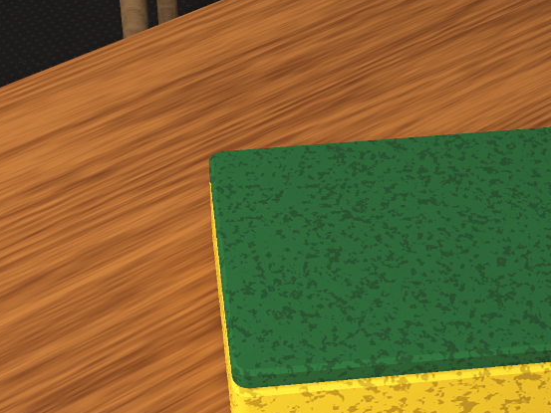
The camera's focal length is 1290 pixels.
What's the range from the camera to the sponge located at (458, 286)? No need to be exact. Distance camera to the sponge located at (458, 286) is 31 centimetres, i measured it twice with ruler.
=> 31 centimetres
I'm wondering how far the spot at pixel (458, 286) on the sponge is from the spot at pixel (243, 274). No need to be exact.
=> 5 centimetres
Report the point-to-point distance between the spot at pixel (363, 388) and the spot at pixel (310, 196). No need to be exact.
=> 6 centimetres
